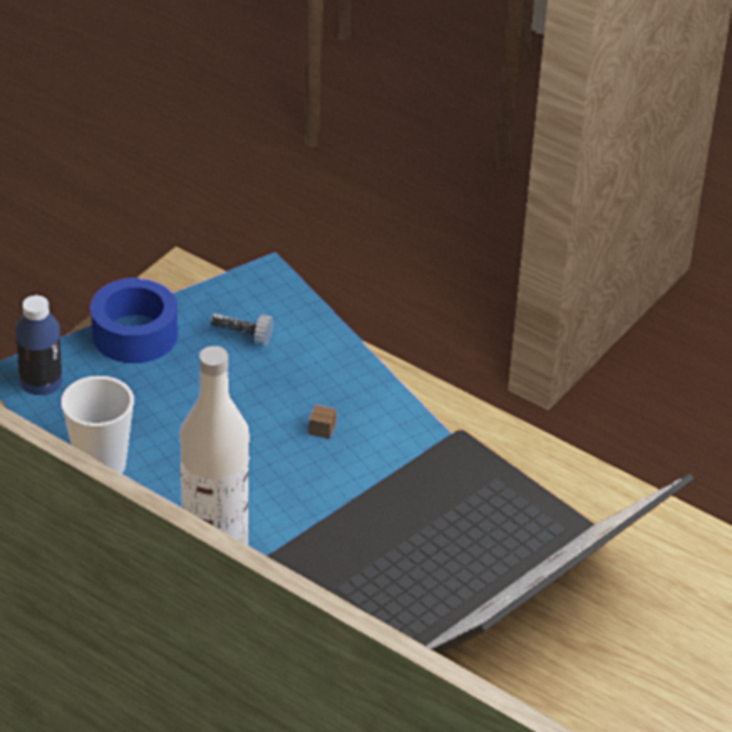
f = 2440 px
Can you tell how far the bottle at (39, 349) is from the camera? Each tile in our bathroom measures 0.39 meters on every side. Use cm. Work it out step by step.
Actual size ≈ 5.1 cm
Opposite edges: (18, 347), (60, 344)
Size in pixels = √((60 - 18)² + (347 - 344)²) = 42 px
Distance = focal length · actual size / size in pixels = 2440 · 5.1 / 42 = 296.3 cm
